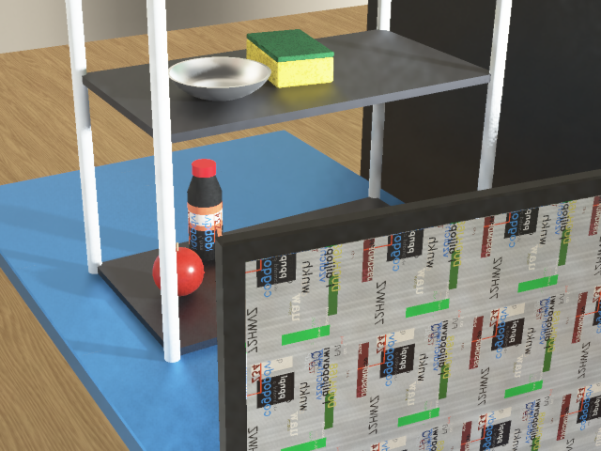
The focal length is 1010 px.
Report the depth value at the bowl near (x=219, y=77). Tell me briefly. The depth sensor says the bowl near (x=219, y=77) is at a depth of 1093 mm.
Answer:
The bowl near (x=219, y=77) sits 1093 mm from the camera.
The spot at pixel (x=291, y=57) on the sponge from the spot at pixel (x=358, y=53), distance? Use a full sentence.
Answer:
From the spot at pixel (x=291, y=57) on the sponge to the spot at pixel (x=358, y=53) it is 160 mm.
